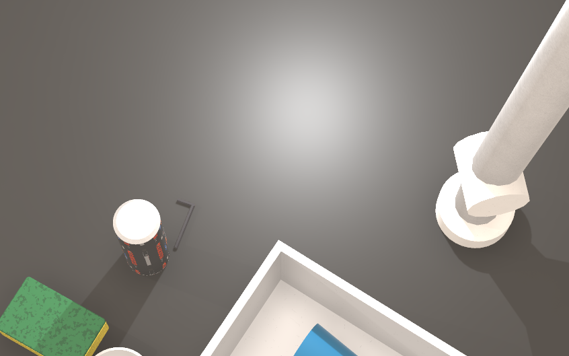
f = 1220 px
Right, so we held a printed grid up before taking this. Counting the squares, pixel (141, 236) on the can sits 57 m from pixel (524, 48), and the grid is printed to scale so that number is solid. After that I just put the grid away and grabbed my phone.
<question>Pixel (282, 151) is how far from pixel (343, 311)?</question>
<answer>Roughly 23 cm.</answer>
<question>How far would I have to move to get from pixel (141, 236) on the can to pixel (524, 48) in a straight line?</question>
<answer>Roughly 57 cm. The 57 m figure must have the wrong number or unit.</answer>
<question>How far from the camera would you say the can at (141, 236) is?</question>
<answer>I'd say 135 cm.</answer>
